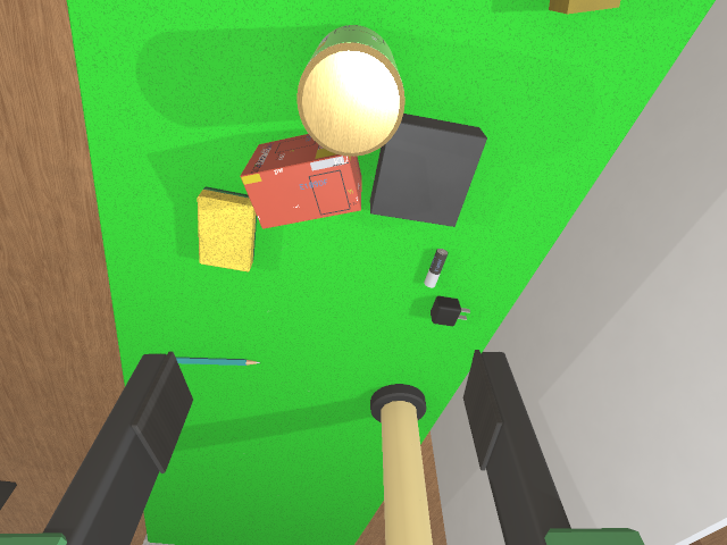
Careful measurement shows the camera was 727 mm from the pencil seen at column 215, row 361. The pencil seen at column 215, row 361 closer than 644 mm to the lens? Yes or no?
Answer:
no
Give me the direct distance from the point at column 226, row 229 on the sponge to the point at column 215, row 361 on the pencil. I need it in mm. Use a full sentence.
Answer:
Going straight from the point at column 226, row 229 on the sponge to the point at column 215, row 361 on the pencil covers 306 mm.
